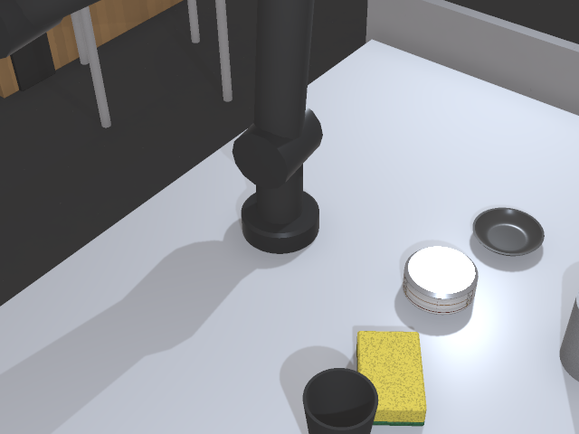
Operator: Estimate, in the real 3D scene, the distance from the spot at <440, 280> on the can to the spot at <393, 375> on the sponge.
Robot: Around 144 millimeters
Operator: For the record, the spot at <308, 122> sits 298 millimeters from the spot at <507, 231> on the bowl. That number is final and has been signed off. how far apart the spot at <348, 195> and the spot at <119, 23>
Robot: Around 2004 millimeters
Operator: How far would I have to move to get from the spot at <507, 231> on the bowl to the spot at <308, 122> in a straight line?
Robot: 298 millimeters
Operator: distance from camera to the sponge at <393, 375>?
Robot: Around 876 millimeters
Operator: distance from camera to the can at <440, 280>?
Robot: Around 969 millimeters
